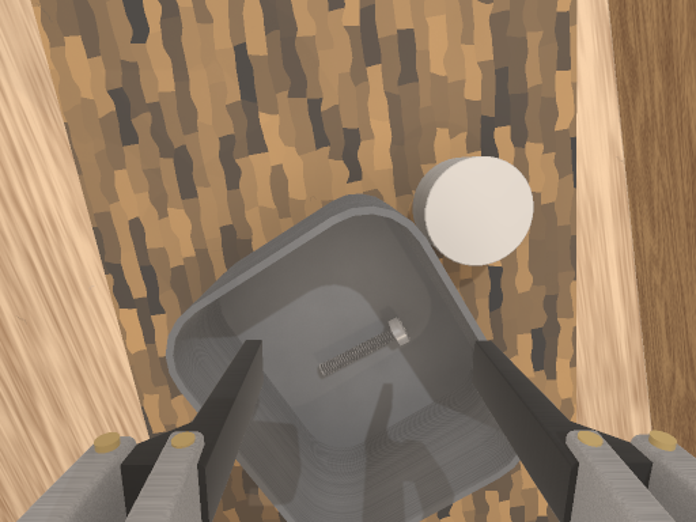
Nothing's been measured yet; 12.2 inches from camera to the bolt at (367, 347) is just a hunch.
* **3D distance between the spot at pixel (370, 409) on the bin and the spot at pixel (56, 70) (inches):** 9.9
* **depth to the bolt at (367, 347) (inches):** 9.2
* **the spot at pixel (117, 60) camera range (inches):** 8.2
